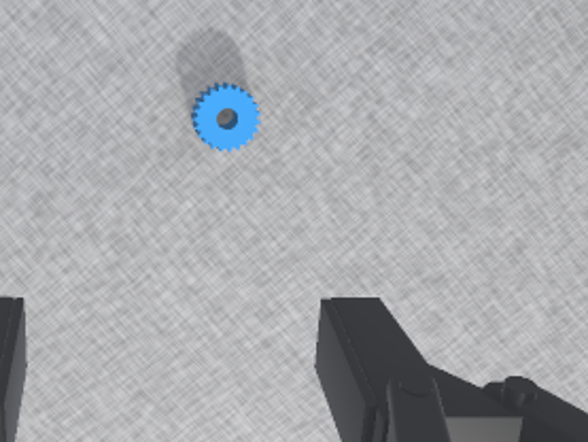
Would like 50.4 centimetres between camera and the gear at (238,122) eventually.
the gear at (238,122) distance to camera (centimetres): 44.8
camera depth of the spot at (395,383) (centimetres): 13.7
